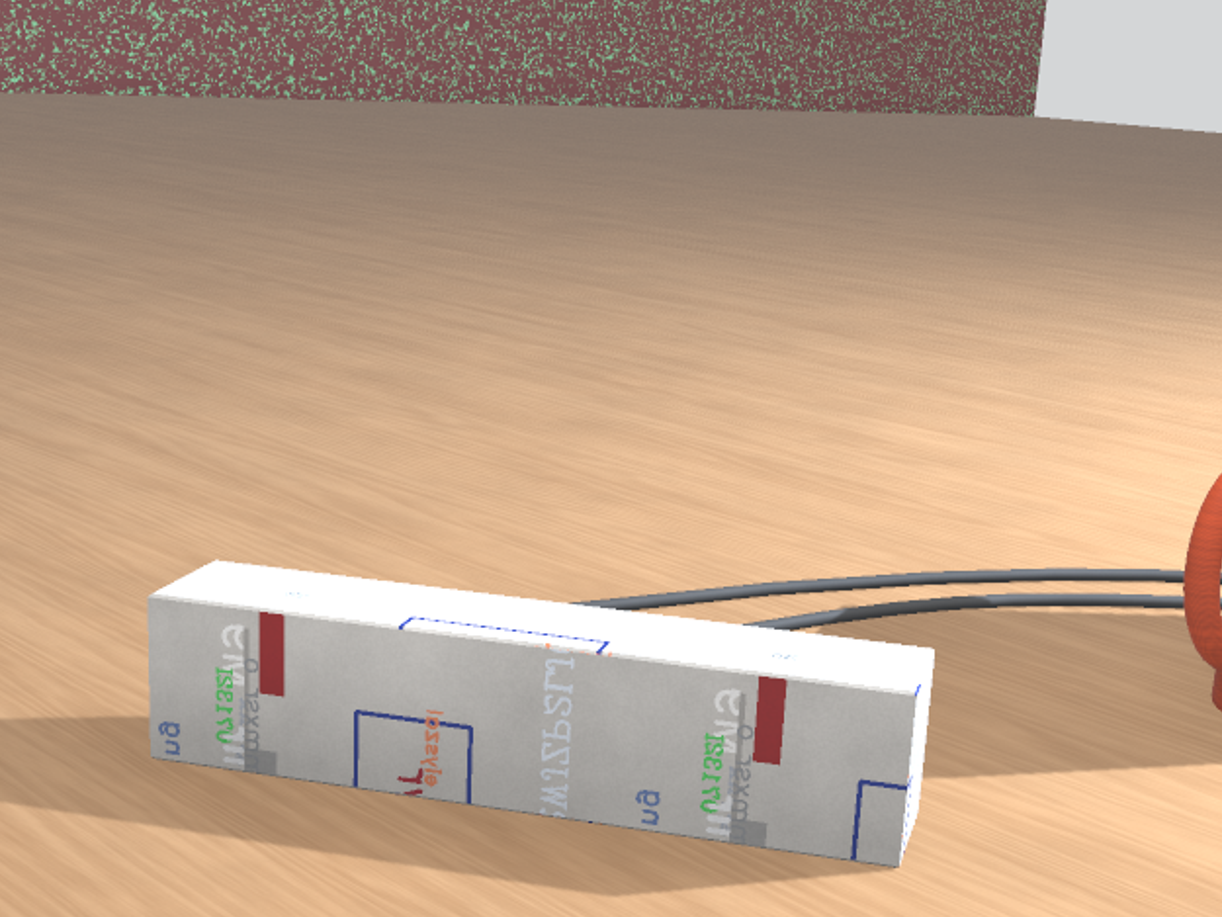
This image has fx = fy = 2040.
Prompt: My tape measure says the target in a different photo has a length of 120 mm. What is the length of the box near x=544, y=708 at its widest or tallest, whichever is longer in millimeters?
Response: 197

